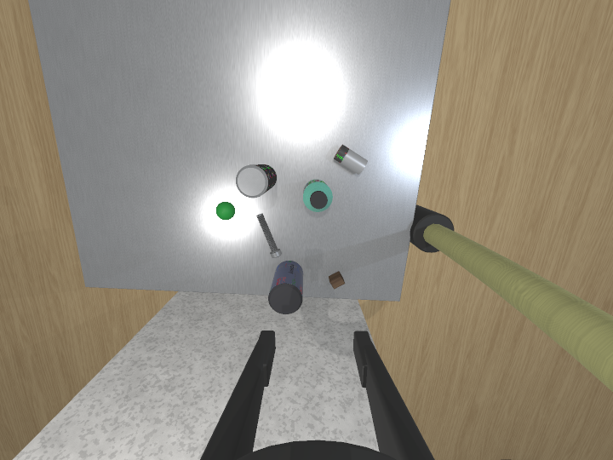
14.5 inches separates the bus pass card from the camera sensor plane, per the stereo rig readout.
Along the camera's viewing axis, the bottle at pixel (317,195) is 16.6 inches out.
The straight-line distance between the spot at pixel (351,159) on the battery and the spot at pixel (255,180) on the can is 7.9 inches.
